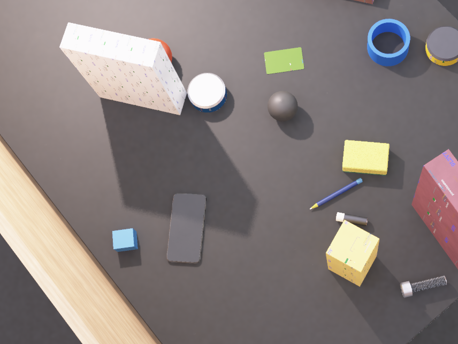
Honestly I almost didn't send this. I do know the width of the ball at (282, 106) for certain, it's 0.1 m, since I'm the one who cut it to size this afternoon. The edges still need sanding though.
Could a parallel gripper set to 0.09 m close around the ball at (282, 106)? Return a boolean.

False

